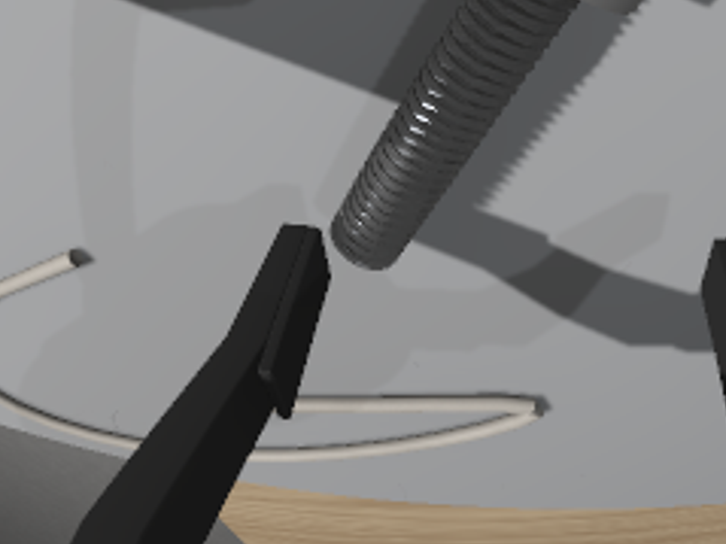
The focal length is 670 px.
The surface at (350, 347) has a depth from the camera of 19 centimetres.
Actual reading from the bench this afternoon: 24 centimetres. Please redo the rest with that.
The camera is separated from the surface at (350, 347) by 24 centimetres.
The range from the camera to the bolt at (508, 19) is 11 centimetres.
